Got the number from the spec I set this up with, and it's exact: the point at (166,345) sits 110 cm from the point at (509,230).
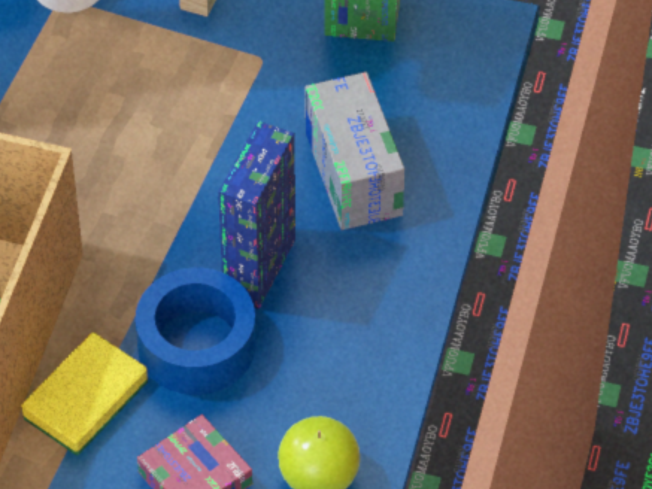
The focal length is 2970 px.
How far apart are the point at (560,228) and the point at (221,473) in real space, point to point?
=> It comes to 46 cm.
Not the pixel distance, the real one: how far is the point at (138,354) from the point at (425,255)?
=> 28 cm
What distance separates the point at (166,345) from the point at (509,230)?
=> 110 cm
